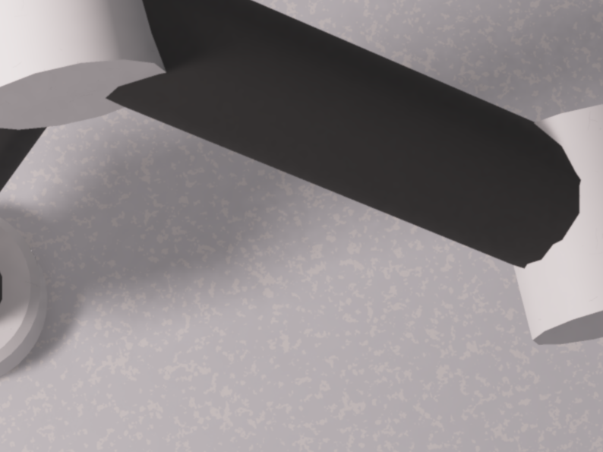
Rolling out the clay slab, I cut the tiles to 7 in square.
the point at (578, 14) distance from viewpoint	44.6 in
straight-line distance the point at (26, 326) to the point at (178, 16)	15 in
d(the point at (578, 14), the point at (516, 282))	5.2 in
